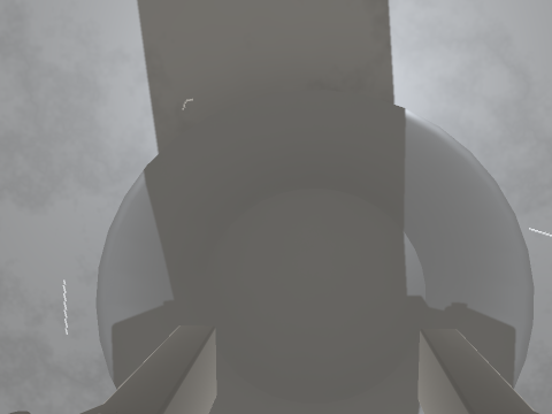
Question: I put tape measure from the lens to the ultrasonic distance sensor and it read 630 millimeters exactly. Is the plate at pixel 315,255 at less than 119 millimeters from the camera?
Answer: No.

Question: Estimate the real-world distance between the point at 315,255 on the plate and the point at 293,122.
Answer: 47 millimeters.

